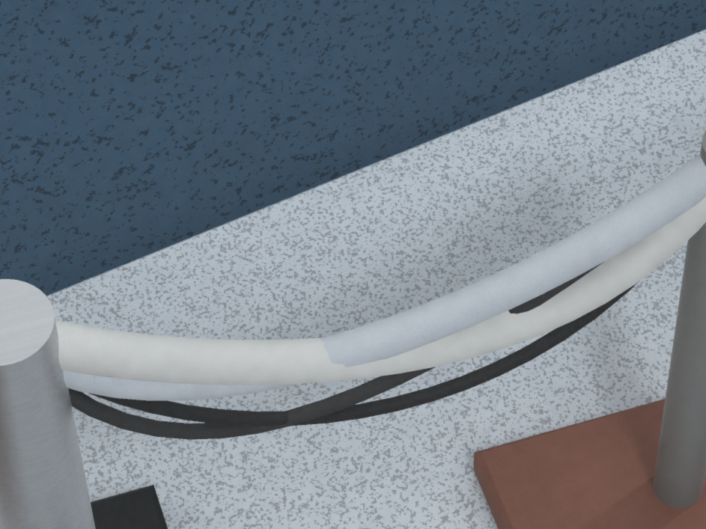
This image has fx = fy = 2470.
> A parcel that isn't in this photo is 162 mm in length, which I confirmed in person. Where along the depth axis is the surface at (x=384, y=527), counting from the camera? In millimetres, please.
862
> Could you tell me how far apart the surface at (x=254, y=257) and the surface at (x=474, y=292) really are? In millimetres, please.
224
